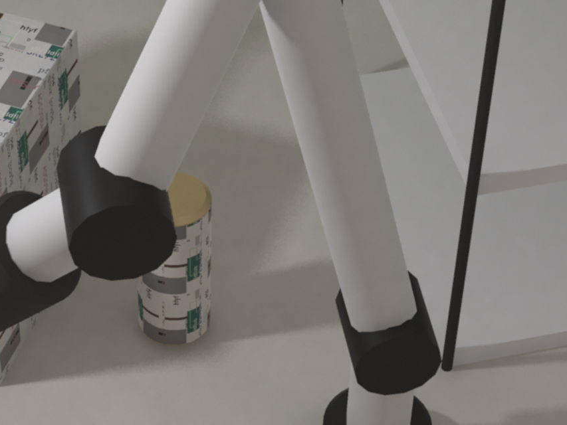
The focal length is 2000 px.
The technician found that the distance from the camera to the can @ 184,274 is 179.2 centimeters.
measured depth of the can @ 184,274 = 179.2 centimeters.
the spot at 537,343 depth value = 186.9 centimeters.
